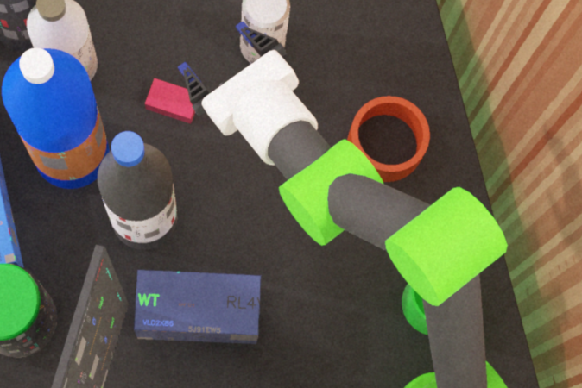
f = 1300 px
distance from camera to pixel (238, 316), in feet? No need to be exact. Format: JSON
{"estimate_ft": 5}
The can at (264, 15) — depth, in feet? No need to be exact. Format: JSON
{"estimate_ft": 5}
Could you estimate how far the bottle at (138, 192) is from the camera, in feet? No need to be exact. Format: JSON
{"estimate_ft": 4}
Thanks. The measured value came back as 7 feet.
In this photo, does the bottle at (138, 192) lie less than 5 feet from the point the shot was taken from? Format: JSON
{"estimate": false}
